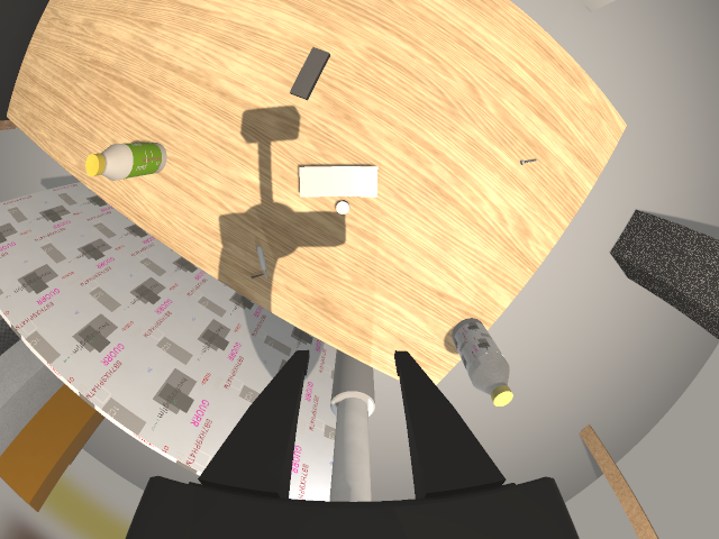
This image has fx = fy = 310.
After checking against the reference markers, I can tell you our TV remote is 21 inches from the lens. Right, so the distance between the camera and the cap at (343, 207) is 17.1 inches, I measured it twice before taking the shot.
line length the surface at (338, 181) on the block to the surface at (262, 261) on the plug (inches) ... 7.1
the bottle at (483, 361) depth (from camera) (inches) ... 16.1
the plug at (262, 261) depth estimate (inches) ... 18.6
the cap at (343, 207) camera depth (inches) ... 17.1
